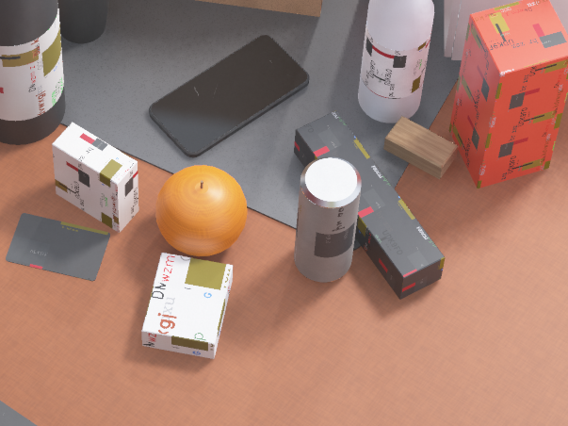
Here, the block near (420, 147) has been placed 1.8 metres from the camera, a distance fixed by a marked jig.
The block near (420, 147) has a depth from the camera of 1.8 metres.
